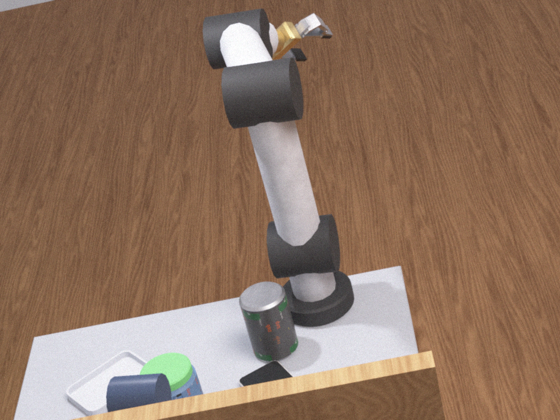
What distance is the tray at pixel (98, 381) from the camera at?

~1.9 meters

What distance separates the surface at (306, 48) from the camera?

~4.85 meters

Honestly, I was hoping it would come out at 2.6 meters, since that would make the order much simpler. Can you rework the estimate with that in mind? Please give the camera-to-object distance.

~4.85 meters

